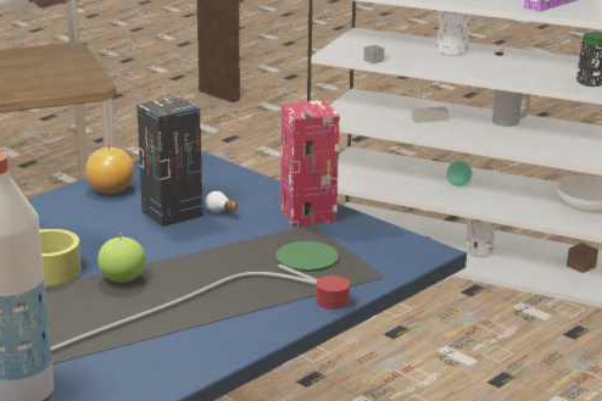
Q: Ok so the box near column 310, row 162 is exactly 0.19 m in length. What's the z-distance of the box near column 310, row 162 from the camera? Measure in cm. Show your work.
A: Actual span ~ 19.0 cm (given)
Edges: (308, 223), (311, 102)
Span in pixels = sqrt((311 - 308)**2 + (223 - 102)**2) = 121 px
Focal length ~ 1250 px
Distance = focal length * actual span / span in pixels = 1250 * 19.0 / 121 = 196.3 cm
